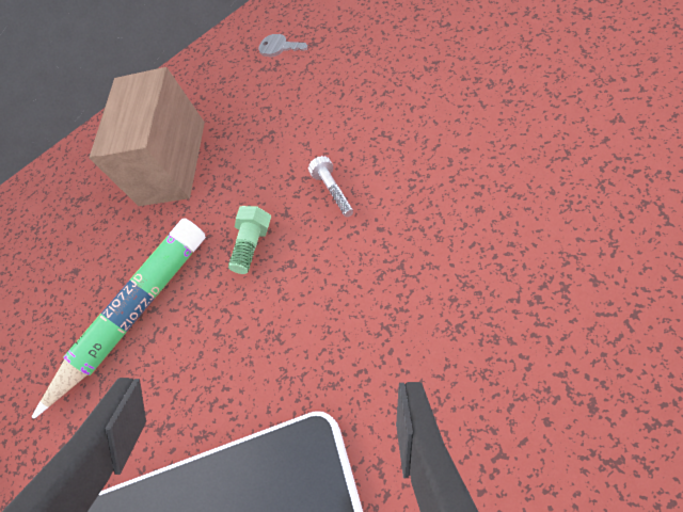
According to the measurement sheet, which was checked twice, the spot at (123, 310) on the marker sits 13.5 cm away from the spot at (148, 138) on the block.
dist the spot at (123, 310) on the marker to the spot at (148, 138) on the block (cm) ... 13.5
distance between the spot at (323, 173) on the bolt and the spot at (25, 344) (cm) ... 28.2
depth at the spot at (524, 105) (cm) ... 42.7
